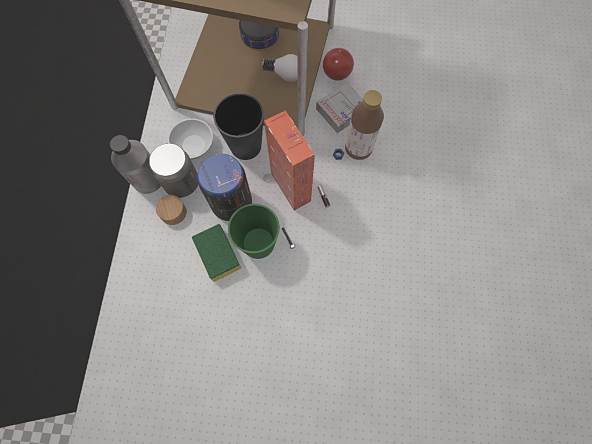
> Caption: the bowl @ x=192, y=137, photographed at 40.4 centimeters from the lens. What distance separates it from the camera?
40.4 centimeters
